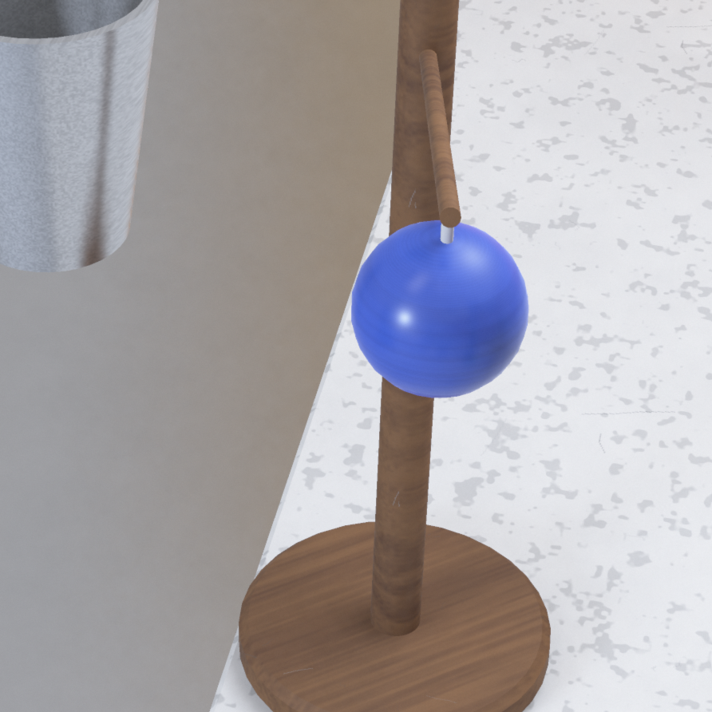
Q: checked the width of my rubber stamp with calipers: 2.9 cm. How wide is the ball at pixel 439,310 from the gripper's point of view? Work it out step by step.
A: Distance: about 68.4 cm
Endpoints: (351, 301), (528, 317)
Size in pixels = sqrt((528 - 351)^2 + (317 - 301)^2) = 178 px
Focal length: about 2880 px
True size = distance * size in pixels / focal length = 68.4 * 178 / 2880 = 4.2 cm
